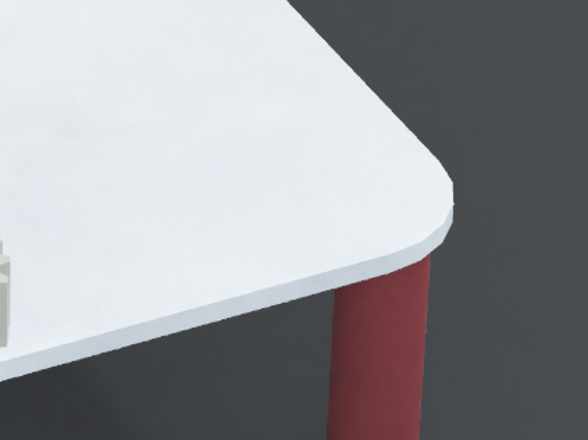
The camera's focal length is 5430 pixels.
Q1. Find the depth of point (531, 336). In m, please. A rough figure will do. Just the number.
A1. 1.5

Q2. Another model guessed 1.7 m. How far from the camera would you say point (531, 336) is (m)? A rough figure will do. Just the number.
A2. 1.5

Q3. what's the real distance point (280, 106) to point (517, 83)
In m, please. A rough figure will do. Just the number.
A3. 0.2

